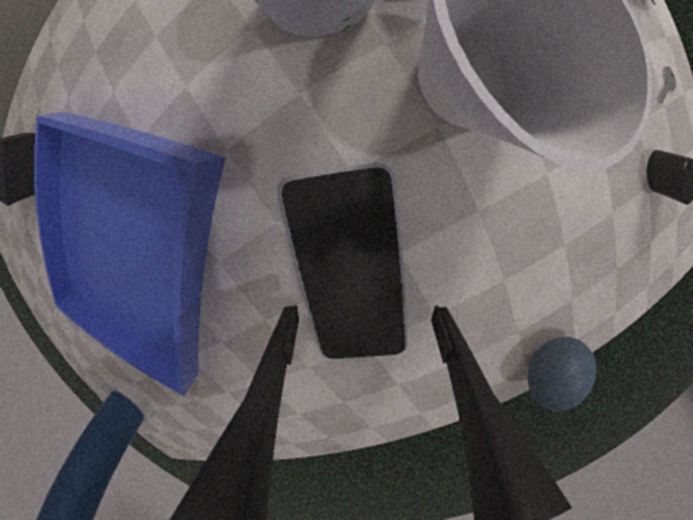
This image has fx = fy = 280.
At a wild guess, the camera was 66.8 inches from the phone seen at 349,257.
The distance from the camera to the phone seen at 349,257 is 6.8 inches.
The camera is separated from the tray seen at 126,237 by 7.4 inches.
